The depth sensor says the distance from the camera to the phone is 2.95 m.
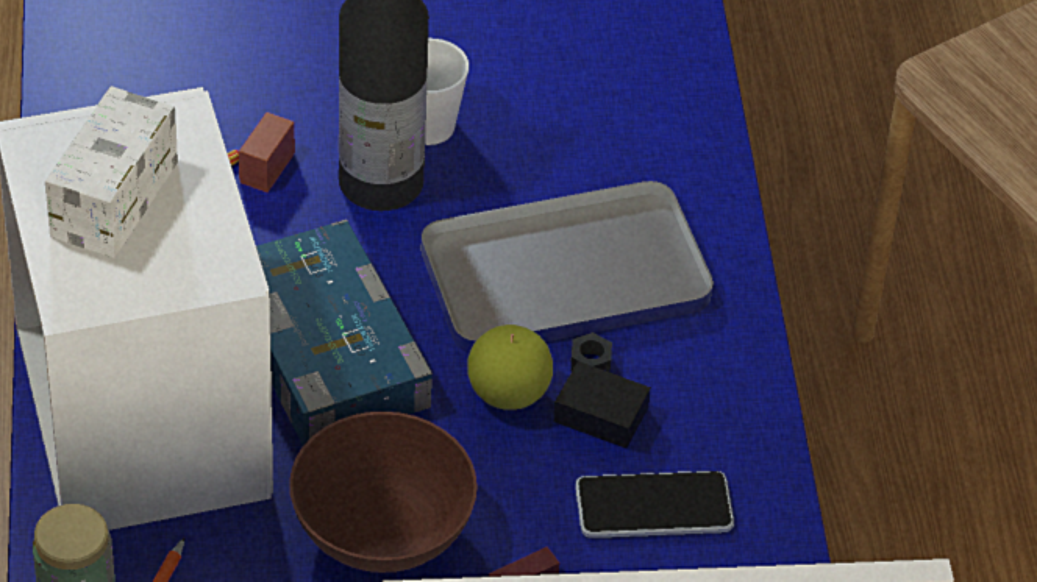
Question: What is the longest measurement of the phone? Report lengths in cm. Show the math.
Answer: Distance from the camera = 295.0 cm (from the question)
Opposite edges: (579, 507), (730, 501)
Apparent size = √((730 - 579)² + (507 - 501)²) = 151 px
Focal length ≈ 3150 px
Physical size = distance from the camera × apparent size / focal length = 295.0 × 151 / 3150 = 14.1 cm
